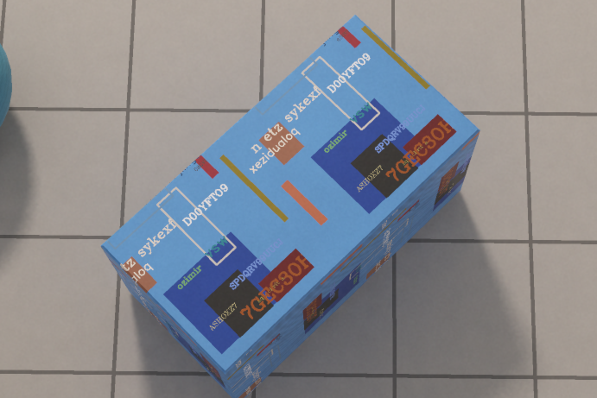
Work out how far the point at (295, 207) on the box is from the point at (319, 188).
1.1 centimeters
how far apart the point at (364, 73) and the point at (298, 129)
3.3 centimeters
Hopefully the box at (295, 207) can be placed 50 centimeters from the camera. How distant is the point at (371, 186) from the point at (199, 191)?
6.3 centimeters
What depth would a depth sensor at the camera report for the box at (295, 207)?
47.7 centimeters
